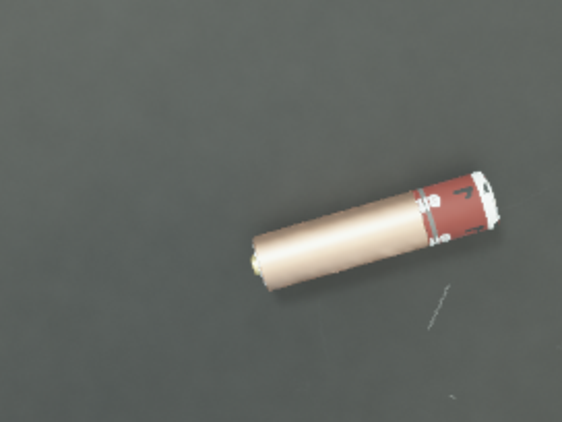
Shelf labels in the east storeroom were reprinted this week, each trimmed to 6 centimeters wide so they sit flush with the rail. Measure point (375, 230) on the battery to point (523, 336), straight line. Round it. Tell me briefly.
Close to 4 centimeters.
